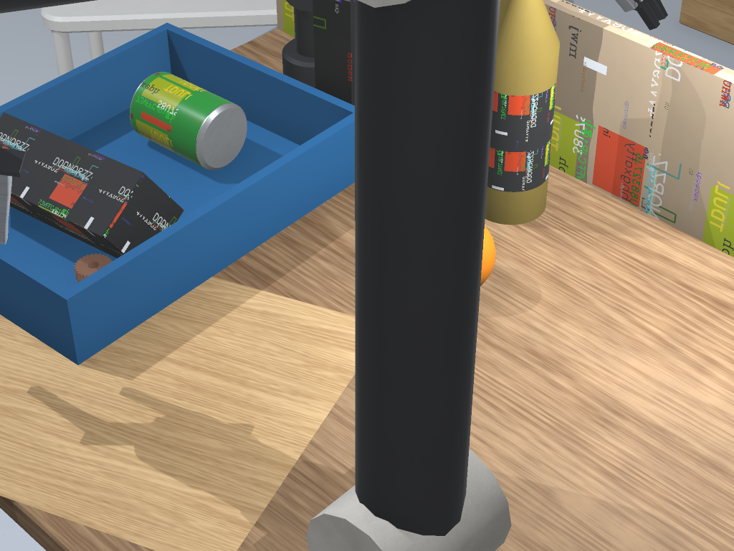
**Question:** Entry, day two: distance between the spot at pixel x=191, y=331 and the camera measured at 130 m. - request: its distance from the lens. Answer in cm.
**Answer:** Roughly 131.1 centimetres. The 130 m figure must have the wrong number or unit.

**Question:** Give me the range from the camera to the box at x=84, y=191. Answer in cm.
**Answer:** Estimated at 132.5 centimetres.

